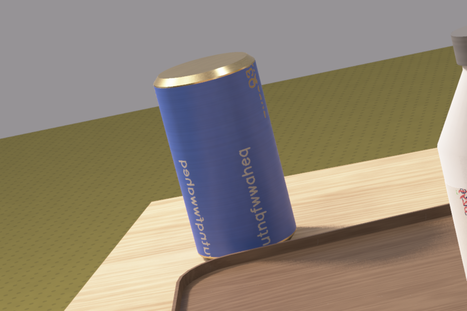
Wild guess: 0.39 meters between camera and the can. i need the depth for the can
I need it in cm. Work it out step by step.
Real size: about 6.5 cm
Endpoints: (175, 166), (275, 141)
Apparent size = sqrt((275 - 175)^2 + (166 - 141)^2) = 103 px
Focal length: about 1510 px
Distance from the camera = focal length * real size / apparent size = 1510 * 6.5 / 103 = 95.3 cm
